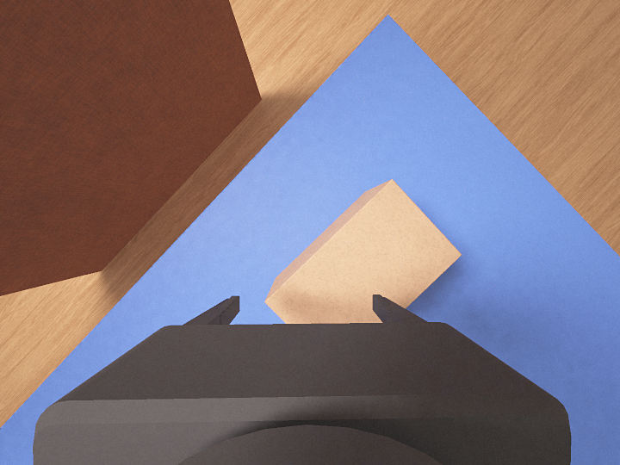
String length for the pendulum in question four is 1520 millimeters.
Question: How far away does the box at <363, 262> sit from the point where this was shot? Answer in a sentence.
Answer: I'd say 186 millimeters.

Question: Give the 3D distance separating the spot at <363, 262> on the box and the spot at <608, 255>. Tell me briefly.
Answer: Around 323 millimeters, point to point.

